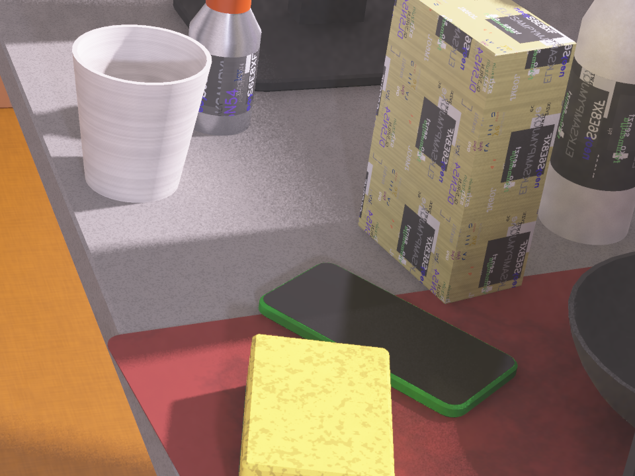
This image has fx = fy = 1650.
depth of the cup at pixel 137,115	99 cm
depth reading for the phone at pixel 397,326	93 cm
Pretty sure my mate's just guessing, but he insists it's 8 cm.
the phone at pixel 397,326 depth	93 cm
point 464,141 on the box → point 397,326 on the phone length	11 cm
